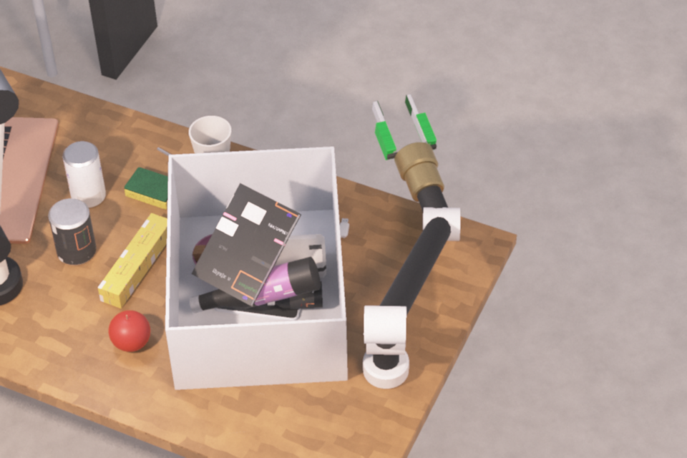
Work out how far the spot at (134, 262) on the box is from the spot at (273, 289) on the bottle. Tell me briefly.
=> Roughly 0.29 m.
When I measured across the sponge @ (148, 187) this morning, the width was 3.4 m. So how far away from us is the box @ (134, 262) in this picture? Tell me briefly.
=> 3.06 m, roughly.
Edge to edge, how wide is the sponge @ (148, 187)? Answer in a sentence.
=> 3.4 m can't be right. It looks like about 0.08 m.
